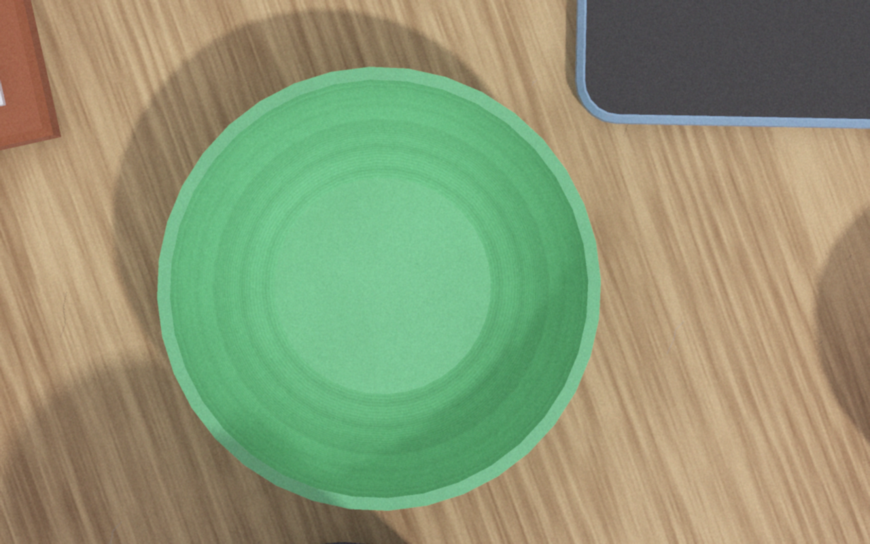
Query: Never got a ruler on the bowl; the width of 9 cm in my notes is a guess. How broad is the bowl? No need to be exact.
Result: 10 cm
